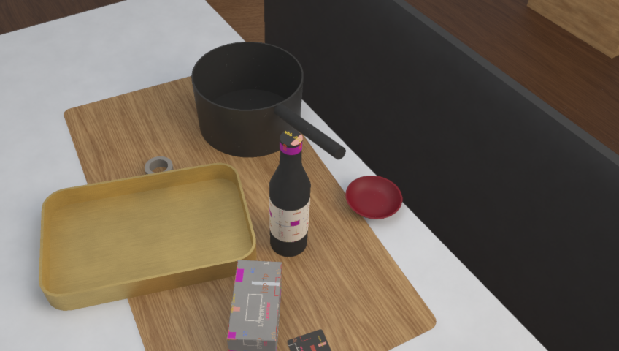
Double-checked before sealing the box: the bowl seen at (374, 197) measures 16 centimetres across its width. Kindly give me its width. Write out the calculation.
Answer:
True span = 16.0 cm, as given
So the width is 16.0 cm.
